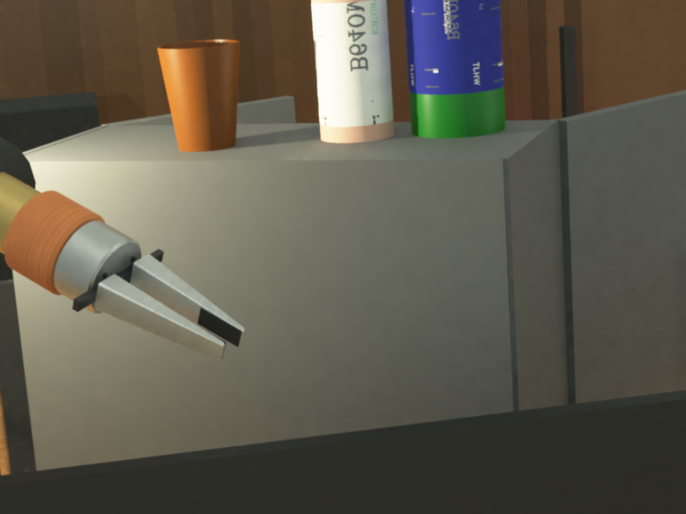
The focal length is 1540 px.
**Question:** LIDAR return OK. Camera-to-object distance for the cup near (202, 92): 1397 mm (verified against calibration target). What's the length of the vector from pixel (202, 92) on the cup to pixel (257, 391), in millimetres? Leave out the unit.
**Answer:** 278

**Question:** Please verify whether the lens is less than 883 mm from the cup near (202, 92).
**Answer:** no

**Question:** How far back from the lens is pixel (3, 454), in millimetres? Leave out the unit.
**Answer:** 1655

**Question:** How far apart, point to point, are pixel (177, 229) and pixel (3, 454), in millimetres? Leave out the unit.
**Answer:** 415

